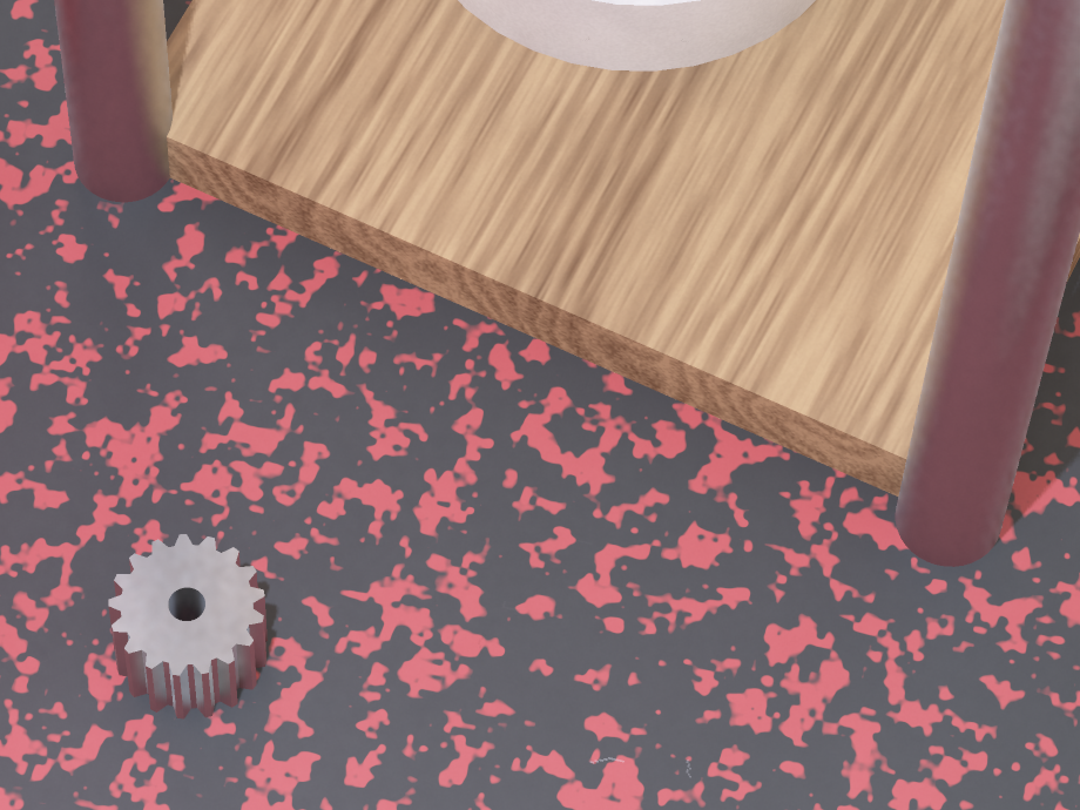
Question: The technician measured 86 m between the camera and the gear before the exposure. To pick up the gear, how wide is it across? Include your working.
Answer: 86 m can't be right, so I'll go by the picture.
Depth ~ 86.3 cm
Endpoints: (112, 630), (265, 621)
Size in the image = sqrt((265 - 112)**2 + (630 - 621)**2) = 153 px
Focal length ~ 4640 px
Real size = depth * size in the image / focal length = 86.3 * 153 / 4640 = 2.8 cm
